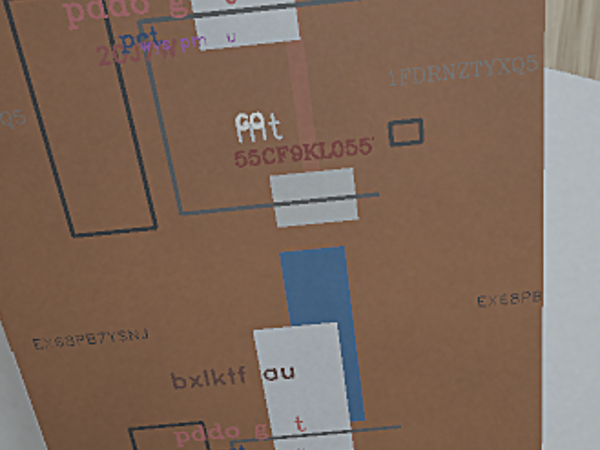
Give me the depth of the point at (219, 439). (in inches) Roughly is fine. Approx. 9 inches.
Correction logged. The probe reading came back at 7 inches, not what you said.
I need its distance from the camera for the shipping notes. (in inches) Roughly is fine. 7 inches.
